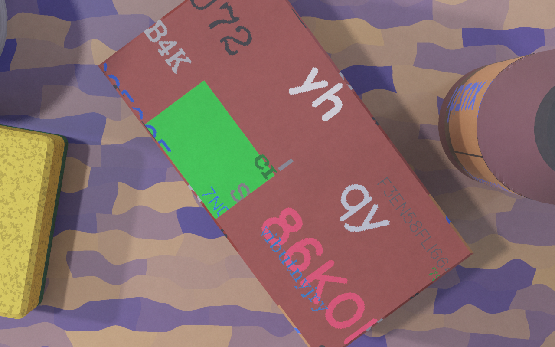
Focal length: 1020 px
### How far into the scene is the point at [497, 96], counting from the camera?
About 29.8 centimetres

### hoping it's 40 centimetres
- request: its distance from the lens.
About 29.8 centimetres

